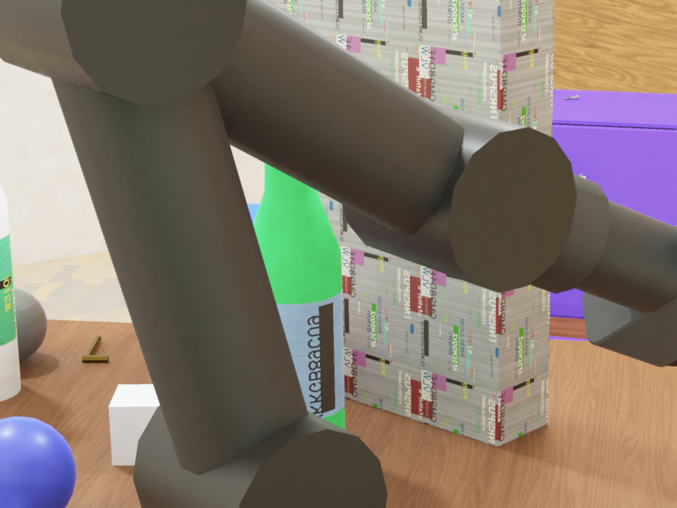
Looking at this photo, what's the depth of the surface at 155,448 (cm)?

74.7

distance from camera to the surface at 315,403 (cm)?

107.2

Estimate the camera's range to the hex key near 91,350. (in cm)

131.3

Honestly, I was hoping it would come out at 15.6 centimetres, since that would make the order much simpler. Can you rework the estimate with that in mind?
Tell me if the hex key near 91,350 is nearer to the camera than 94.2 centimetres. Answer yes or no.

No.

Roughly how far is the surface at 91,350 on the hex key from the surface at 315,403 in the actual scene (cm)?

29.5

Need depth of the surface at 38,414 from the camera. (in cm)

120.3

